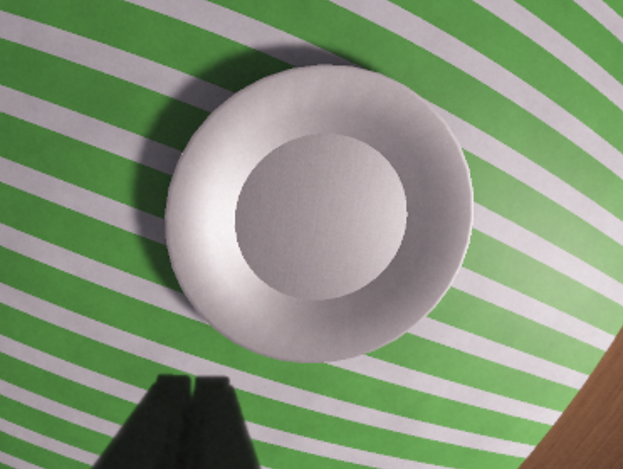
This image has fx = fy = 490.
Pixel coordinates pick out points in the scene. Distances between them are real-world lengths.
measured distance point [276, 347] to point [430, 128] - 20cm.
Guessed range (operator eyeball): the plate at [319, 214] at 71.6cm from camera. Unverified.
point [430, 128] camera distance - 33.3cm.
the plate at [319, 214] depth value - 35.8cm.
